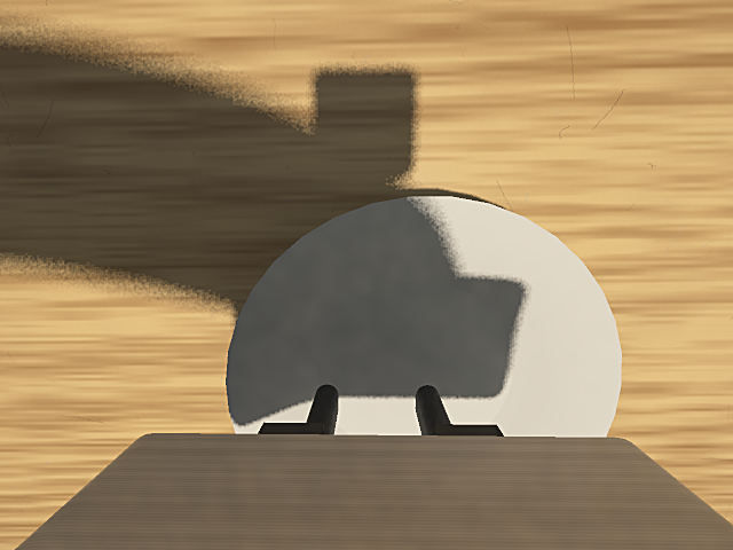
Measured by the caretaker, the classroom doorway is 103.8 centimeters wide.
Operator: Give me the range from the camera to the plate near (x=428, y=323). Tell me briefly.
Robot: Roughly 14.7 centimeters from the viewpoint.
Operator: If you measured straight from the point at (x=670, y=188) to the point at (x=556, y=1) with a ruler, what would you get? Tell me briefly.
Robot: 9.9 centimeters
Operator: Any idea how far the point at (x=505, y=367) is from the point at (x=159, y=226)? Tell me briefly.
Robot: Somewhere around 18.9 centimeters.
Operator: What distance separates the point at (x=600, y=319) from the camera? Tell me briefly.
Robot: Close to 12.6 centimeters.
